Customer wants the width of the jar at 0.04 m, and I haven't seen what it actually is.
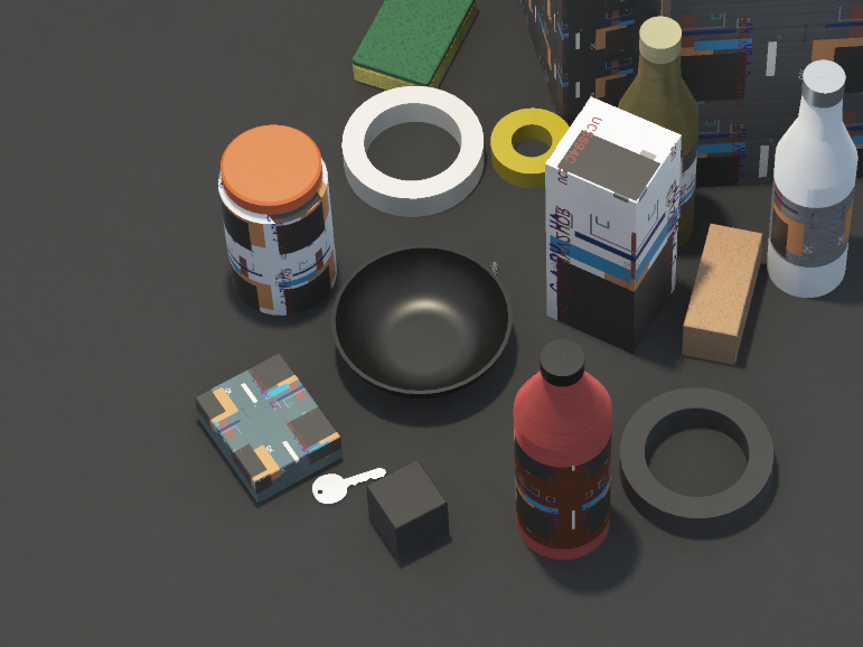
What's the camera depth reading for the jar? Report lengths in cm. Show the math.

Physical span ≈ 7.7 cm
Endpoints: (224, 225), (330, 214)
Span in pixels = √((330 - 224)² + (225 - 214)²) = 107 px
Focal length ≈ 3350 px
Depth = focal length × physical span / span in pixels = 3350 × 7.7 / 107 = 241.1 cm
